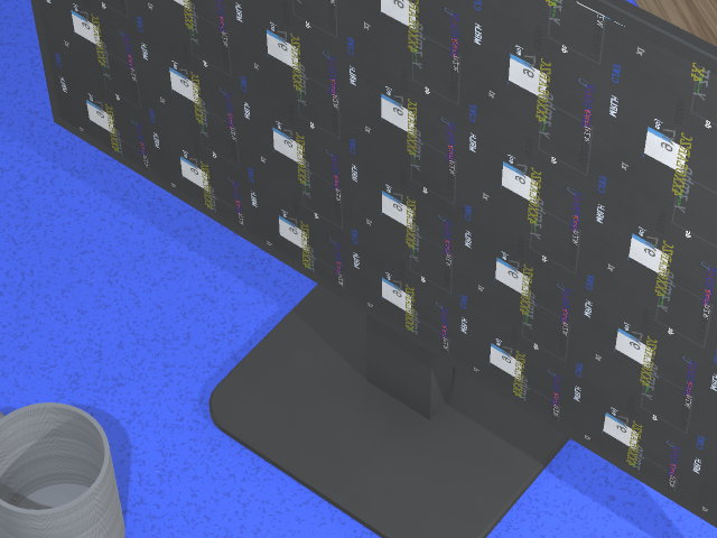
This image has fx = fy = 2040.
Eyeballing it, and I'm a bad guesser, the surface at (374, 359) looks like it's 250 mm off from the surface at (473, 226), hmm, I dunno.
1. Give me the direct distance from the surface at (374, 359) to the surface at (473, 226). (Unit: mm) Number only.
228
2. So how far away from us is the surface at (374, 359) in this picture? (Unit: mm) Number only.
1401
